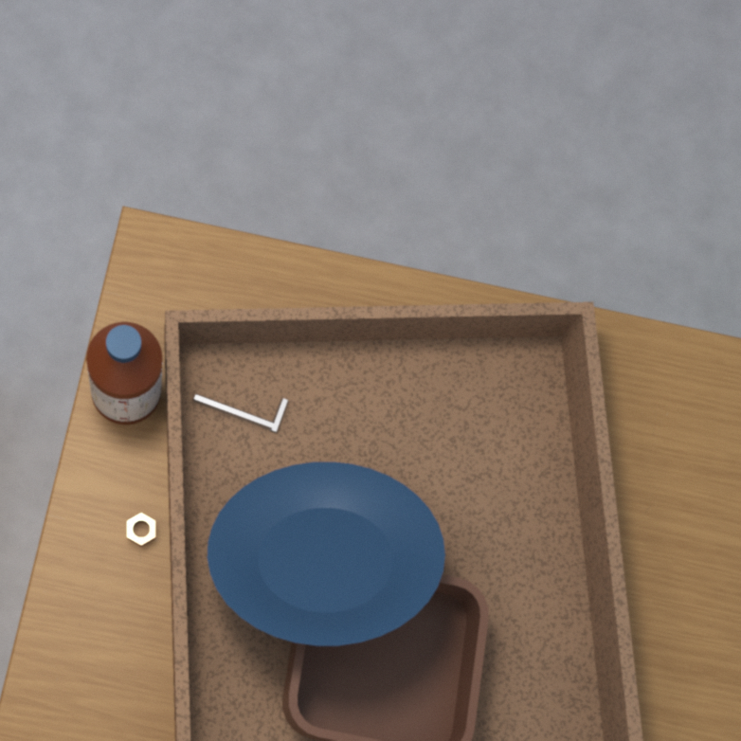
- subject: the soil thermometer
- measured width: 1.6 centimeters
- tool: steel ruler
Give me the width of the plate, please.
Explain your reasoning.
Depth: about 126.8 cm
Opposite edges: (207, 553), (444, 553)
Size in pixels = 444 - 207 = 237 px
Focal length: about 1440 px
Actual size = depth * size in pixels / focal length = 126.8 * 237 / 1440 = 20.9 cm
